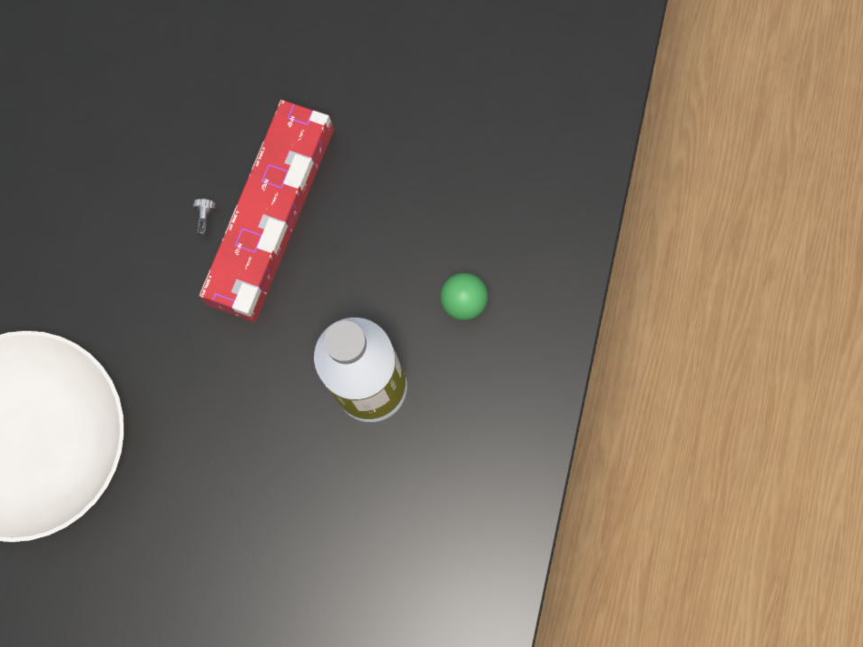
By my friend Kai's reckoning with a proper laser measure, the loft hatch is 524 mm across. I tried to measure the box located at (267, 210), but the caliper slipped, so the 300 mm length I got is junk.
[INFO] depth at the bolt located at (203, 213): 1364 mm
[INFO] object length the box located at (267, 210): 189 mm
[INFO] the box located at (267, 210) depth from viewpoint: 1337 mm
